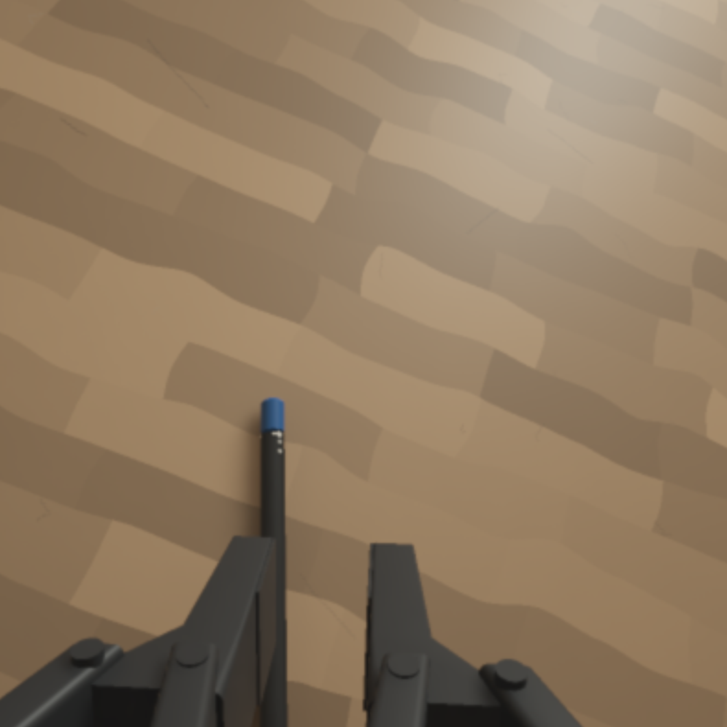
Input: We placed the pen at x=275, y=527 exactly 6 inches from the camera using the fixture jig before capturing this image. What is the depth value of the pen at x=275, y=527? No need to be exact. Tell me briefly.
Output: 6 inches, as you mentioned.
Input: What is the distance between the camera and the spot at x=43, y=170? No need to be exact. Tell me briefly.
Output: 7 inches.
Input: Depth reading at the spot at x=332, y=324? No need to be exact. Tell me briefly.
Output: 7 inches.
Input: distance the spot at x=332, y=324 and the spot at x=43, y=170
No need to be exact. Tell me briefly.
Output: Straight line: 3 inches.
